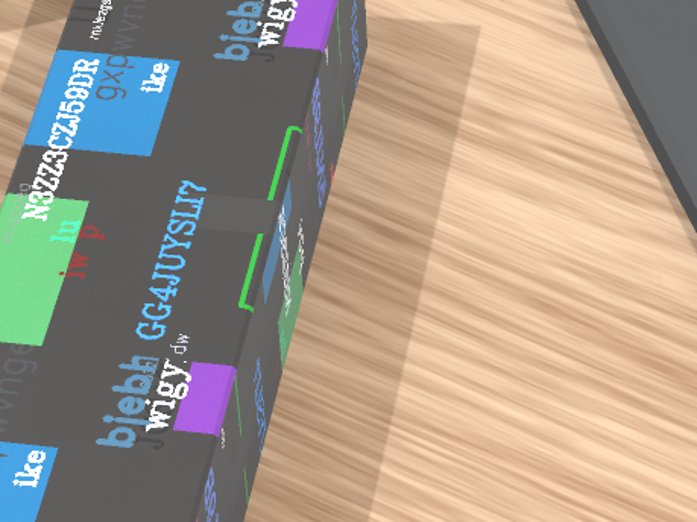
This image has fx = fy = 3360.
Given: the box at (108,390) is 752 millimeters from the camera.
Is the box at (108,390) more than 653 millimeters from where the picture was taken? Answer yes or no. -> yes
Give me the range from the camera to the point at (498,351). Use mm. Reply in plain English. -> The z-distance from the camera to the point at (498,351) is 819 millimeters.
